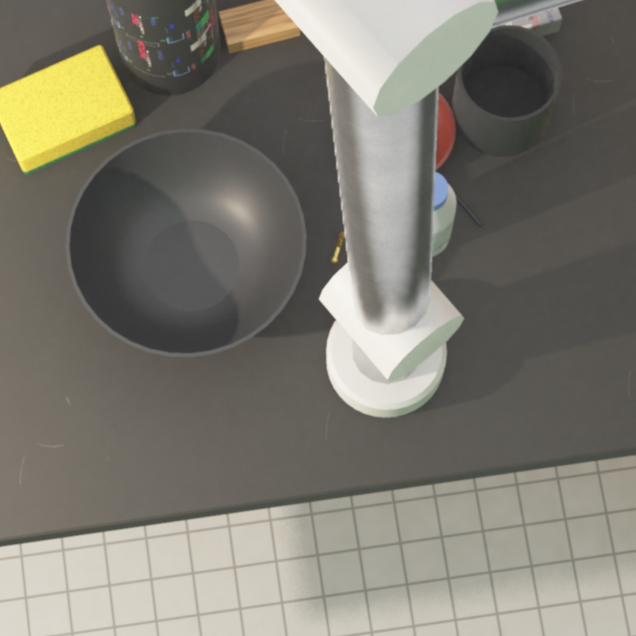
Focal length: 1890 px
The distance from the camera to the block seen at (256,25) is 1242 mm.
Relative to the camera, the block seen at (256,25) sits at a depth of 1242 mm.
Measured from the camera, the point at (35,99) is 1214 mm away.
